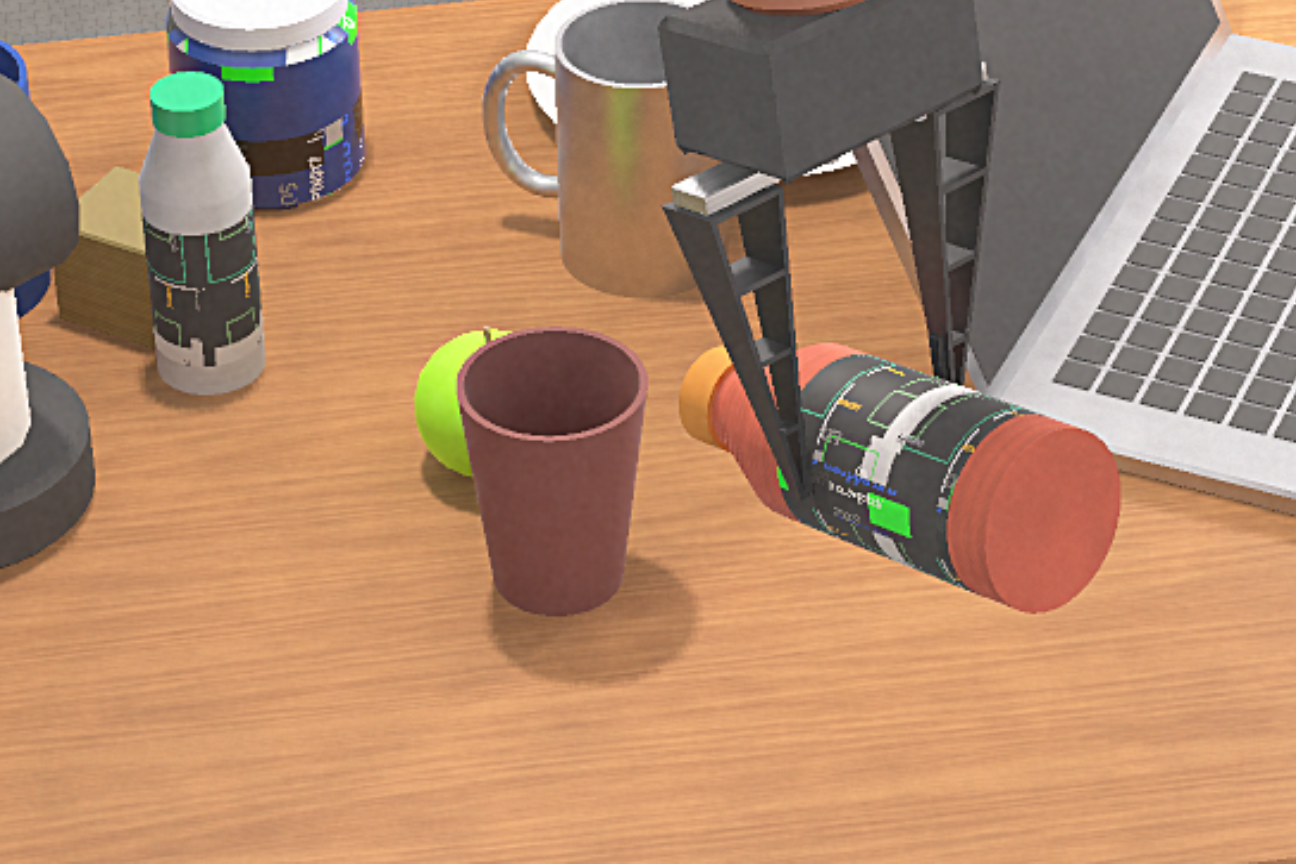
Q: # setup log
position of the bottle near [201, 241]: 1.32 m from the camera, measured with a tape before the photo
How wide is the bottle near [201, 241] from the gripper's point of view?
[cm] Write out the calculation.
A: Distance from the camera = 132.0 cm (your figure)
Endpoints: (146, 238), (252, 228)
Apparent size = sqrt((252 - 146)^2 + (238 - 228)^2) = 106 px
Focal length ≈ 3990 px
Actual size = distance from the camera * apparent size / focal length = 132.0 * 106 / 3990 = 3.5 cm
